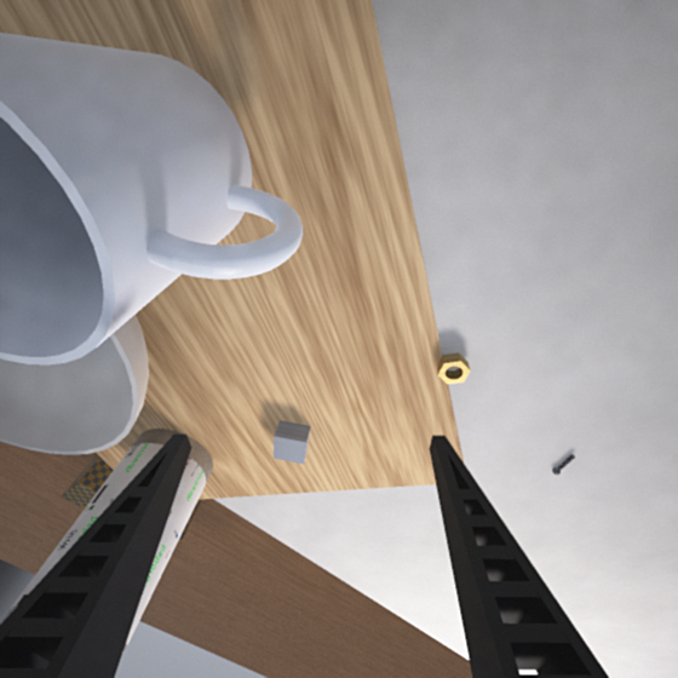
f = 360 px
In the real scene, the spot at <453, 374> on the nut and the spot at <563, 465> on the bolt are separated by 117 mm, point to point.
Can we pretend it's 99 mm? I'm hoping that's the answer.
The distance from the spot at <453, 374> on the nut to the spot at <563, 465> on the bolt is 117 mm.
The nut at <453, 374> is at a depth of 219 mm.
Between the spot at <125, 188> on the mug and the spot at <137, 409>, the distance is 143 mm.
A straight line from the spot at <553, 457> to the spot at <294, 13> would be 293 mm long.
